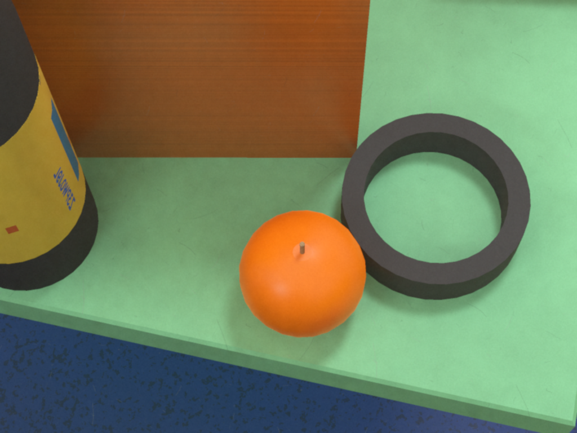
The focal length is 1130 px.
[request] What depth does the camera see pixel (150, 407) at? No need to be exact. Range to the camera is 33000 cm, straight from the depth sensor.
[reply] About 150 cm, going by the photo. Is 33000 cm a typo?
